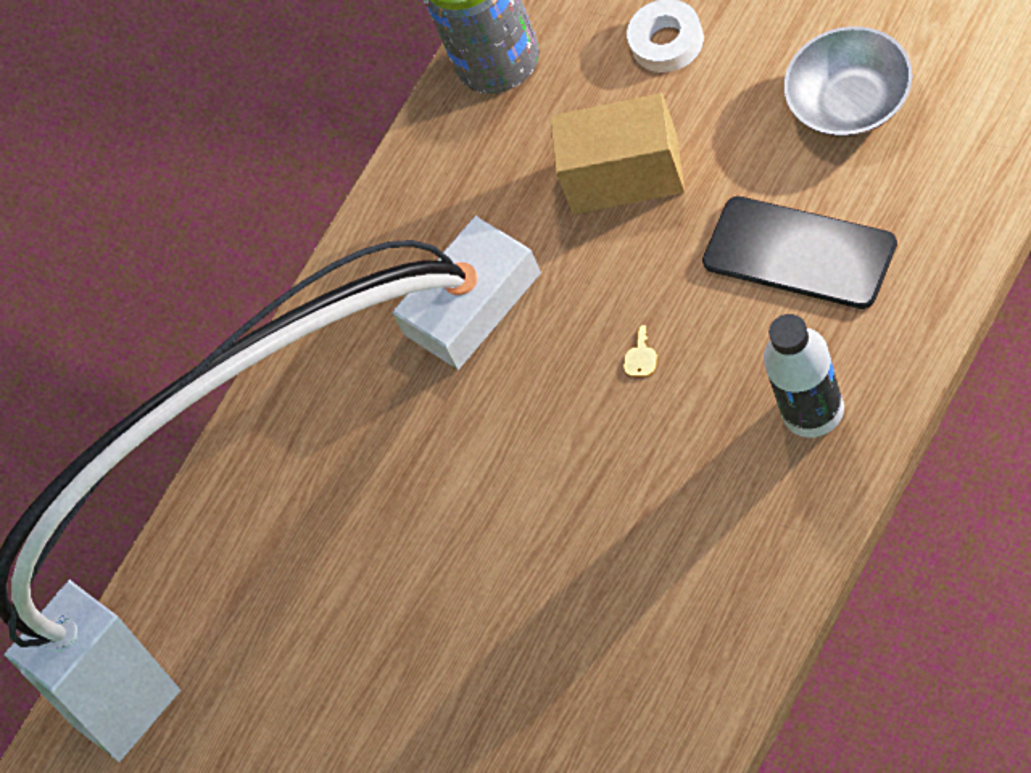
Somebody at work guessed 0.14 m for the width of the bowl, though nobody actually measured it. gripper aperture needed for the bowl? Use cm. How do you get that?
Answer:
Distance from the camera ≈ 259.8 cm
Edges: (805, 124), (892, 37)
Apparent span = √((892 − 805)² + (124 − 37)²) = 123 px
Focal length ≈ 3040 px
True span = distance from the camera × apparent span / focal length = 259.8 × 123 / 3040 = 10.5 cm
